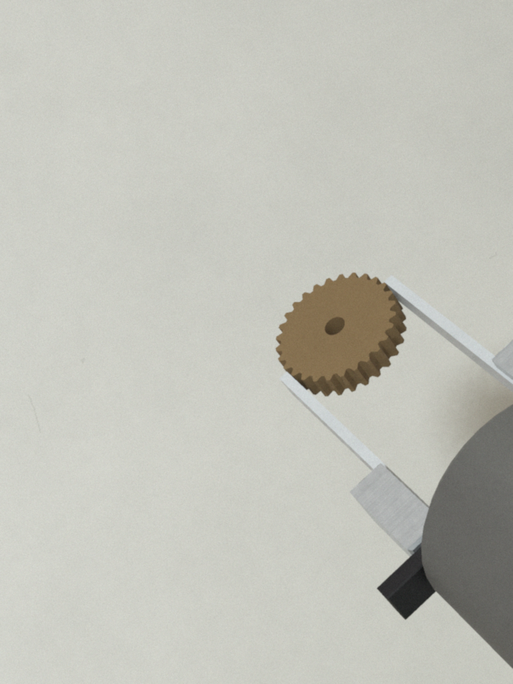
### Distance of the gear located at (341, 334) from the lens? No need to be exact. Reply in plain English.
About 54cm from the camera.

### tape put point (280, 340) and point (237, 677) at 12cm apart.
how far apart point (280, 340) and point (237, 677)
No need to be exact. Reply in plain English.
I'll go with the given 12cm.

